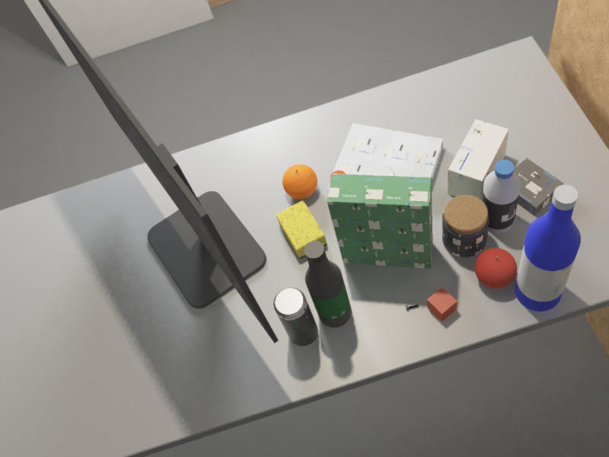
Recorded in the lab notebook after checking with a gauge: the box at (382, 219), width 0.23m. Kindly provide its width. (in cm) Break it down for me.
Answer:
Real span ≈ 23.0 cm (given)
So the width is 23.0 cm.
